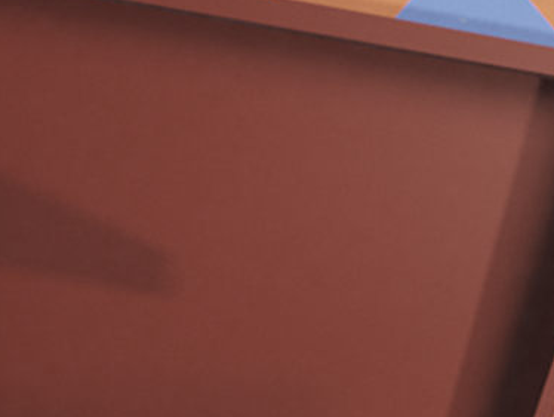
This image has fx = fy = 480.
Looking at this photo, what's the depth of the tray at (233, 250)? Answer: 5.1 in
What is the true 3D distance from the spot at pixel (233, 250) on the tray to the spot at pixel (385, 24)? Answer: 2.6 in
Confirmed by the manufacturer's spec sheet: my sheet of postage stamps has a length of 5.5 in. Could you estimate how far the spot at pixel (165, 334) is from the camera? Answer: 5.4 in
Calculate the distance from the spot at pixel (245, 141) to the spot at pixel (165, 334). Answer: 2.3 in
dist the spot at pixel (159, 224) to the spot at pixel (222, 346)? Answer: 1.5 in
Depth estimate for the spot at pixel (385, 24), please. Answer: 4 in
